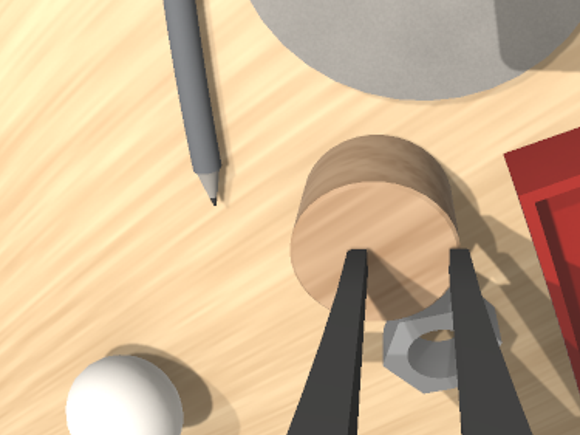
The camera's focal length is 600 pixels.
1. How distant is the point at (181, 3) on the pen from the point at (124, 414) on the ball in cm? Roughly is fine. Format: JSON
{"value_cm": 13}
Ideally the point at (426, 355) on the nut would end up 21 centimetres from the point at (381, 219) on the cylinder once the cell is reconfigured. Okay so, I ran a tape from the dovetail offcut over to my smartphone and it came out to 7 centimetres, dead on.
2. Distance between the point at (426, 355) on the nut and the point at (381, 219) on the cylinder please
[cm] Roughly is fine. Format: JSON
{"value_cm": 7}
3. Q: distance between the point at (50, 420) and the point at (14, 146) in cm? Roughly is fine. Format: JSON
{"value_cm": 14}
